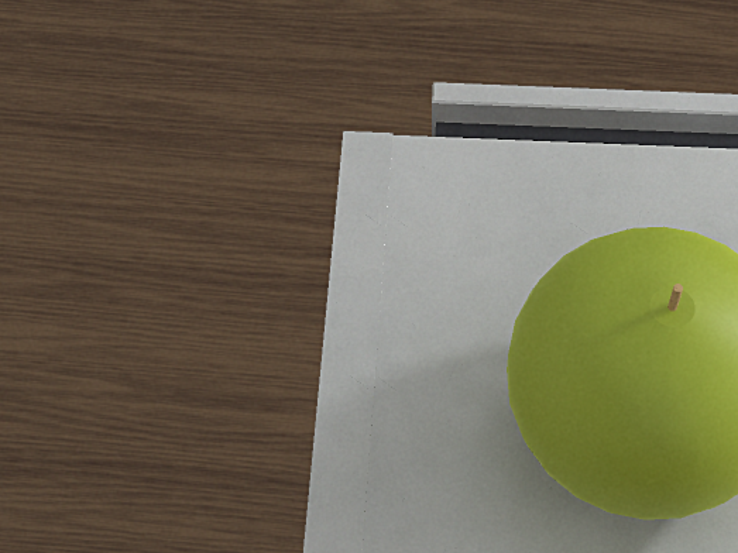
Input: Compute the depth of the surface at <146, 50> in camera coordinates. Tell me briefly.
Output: About 217 centimetres.
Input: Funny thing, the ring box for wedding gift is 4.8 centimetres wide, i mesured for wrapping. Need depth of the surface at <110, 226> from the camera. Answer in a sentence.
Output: The camera is 201.4 centimetres from the surface at <110, 226>.
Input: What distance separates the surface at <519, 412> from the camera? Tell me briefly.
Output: 39.8 centimetres from the camera.
